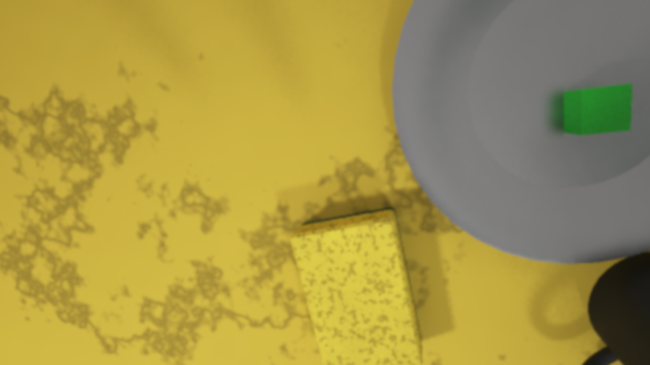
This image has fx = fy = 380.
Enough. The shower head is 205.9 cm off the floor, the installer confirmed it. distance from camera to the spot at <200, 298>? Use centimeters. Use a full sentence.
The spot at <200, 298> is at a depth of 31.6 cm.

